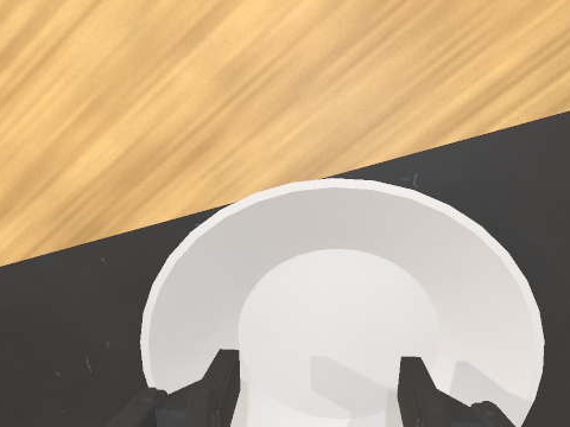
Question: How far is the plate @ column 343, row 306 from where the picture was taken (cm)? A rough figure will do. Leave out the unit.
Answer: 17

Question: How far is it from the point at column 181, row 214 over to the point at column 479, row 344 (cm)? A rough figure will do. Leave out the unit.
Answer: 12

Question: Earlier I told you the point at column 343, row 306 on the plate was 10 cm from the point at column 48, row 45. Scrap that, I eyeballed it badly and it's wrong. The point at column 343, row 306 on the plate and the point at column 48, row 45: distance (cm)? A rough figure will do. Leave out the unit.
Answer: 14

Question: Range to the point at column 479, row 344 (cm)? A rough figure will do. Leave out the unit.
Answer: 16

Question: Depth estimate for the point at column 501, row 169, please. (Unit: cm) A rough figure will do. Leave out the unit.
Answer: 15

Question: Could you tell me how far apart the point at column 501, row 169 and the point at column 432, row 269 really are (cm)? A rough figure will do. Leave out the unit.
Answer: 4

